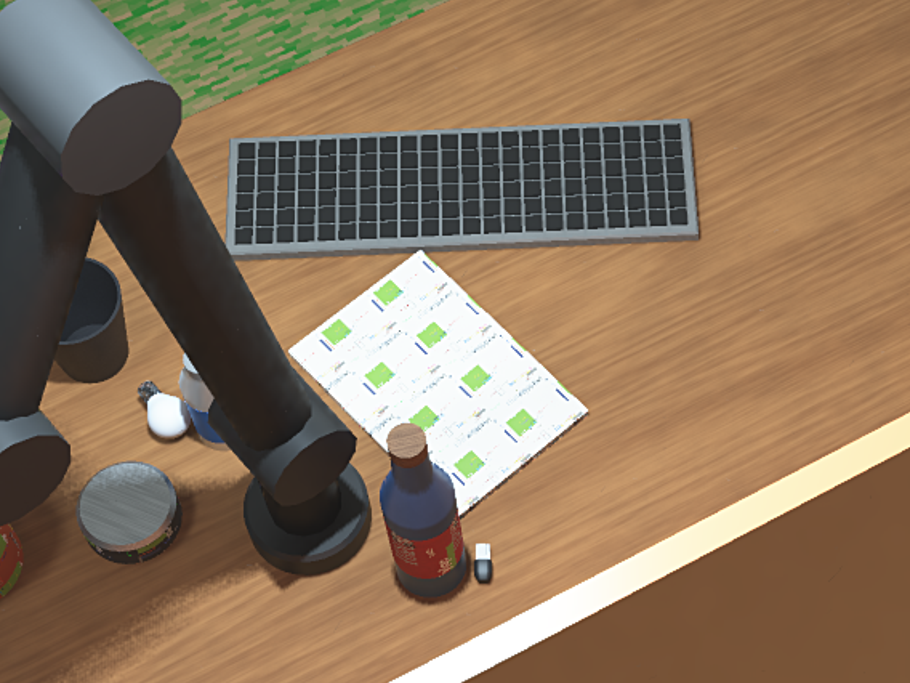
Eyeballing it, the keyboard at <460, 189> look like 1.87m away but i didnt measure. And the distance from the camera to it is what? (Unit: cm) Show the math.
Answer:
True size ~ 43.1 cm
Edge pixels: (227, 199), (693, 179)
Size in pixels = sqrt((693 - 227)**2 + (199 - 179)**2) = 466 px
Focal length ~ 2040 px
Distance = focal length * true size / size in pixels = 2040 * 43.1 / 466 = 188.7 cm
